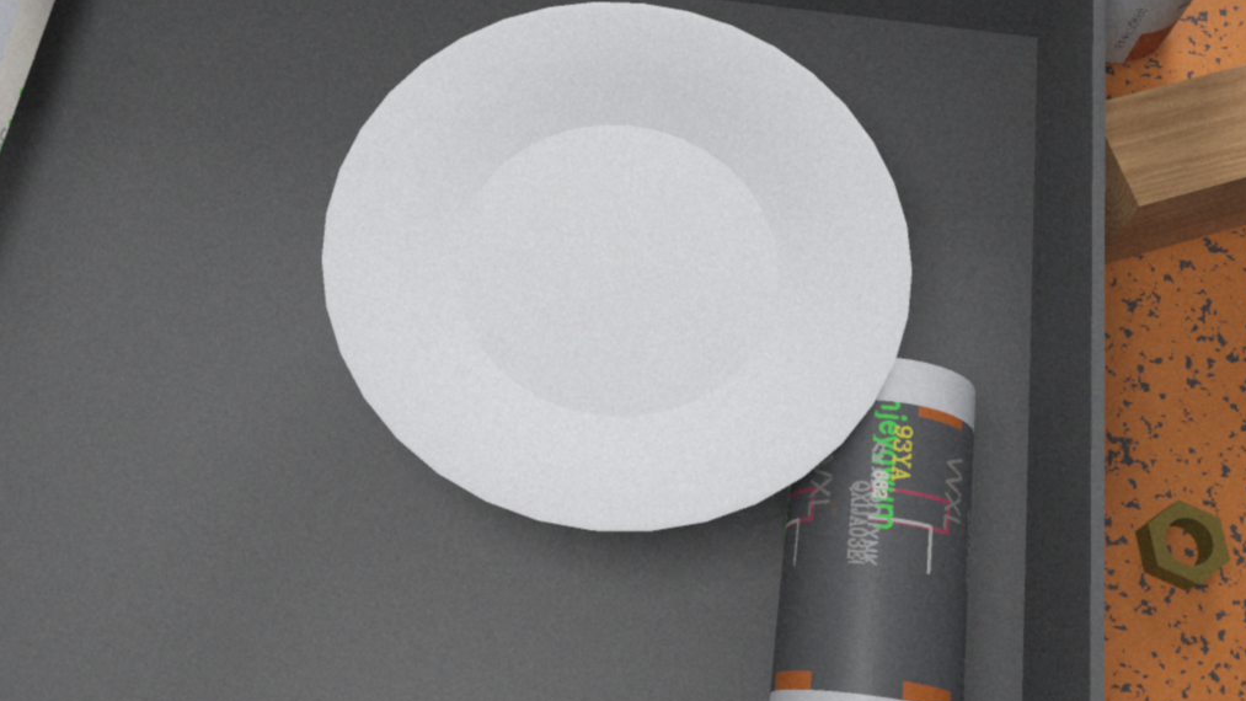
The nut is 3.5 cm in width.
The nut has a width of 3.5 cm.
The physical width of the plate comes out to 21.2 cm.
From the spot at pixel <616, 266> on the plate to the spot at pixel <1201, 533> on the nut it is 24.5 cm.
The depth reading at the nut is 50.9 cm.
